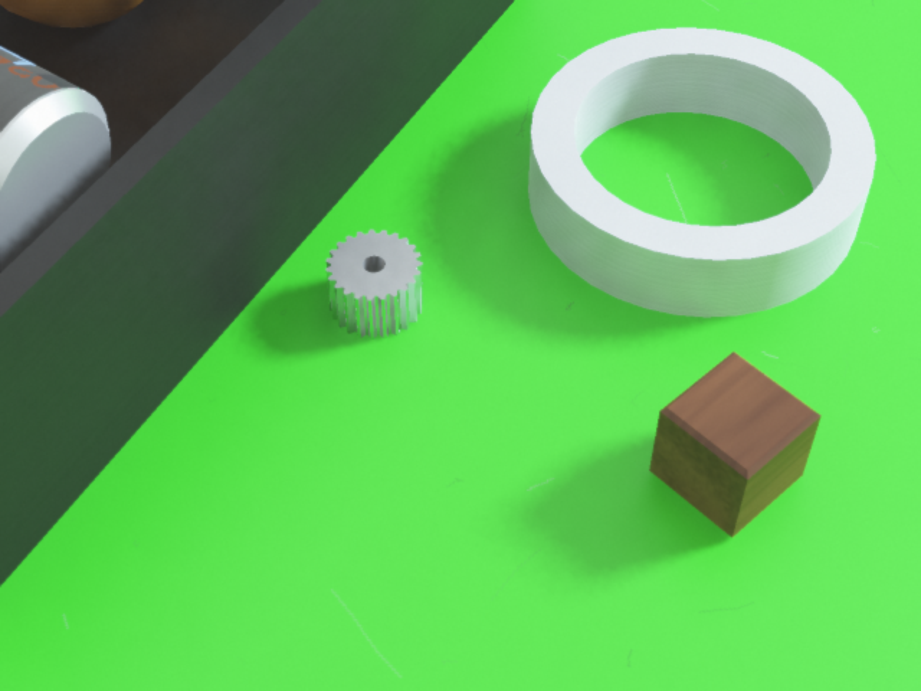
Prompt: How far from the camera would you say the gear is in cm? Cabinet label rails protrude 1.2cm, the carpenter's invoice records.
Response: 40.6cm

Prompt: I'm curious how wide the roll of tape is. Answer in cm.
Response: 9.7cm

